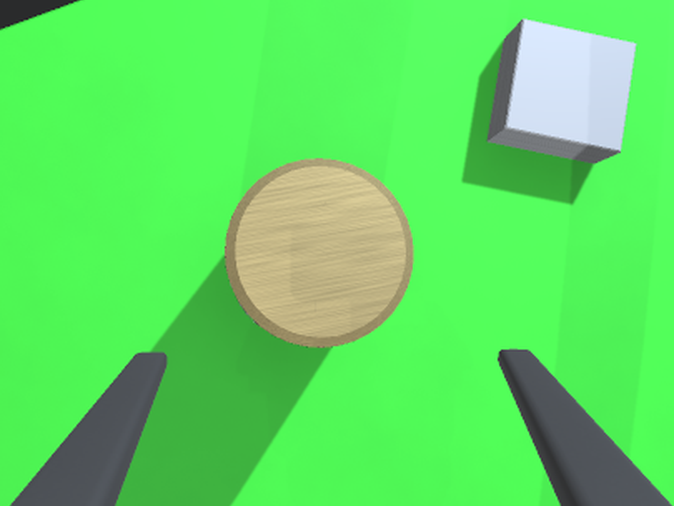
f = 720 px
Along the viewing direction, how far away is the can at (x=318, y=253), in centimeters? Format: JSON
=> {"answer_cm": 27.7}
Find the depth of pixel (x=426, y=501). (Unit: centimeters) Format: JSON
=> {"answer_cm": 38.4}
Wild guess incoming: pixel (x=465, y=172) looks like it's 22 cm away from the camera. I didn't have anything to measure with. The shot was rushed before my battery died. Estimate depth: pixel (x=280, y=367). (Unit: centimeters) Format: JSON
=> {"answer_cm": 38}
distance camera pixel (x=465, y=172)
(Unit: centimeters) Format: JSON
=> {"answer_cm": 40.2}
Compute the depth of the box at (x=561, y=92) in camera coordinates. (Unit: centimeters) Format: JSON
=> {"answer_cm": 38.2}
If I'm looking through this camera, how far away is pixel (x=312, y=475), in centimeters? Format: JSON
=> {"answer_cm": 37.8}
